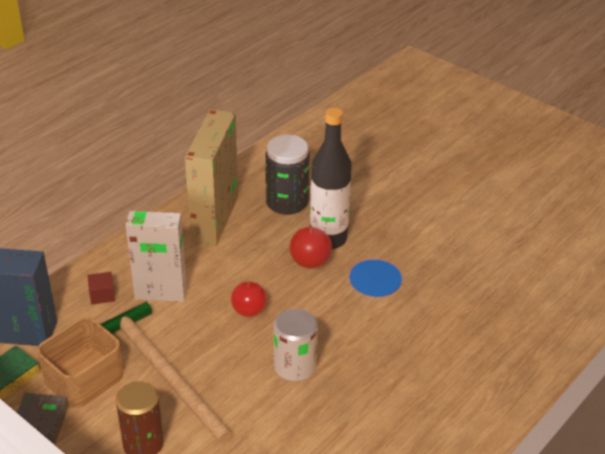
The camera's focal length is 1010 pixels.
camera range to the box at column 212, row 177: 1.89 m
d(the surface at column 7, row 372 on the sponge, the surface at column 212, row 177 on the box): 0.51 m
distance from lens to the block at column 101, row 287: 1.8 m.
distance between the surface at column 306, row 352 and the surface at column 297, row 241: 0.28 m
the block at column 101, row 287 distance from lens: 1.8 m
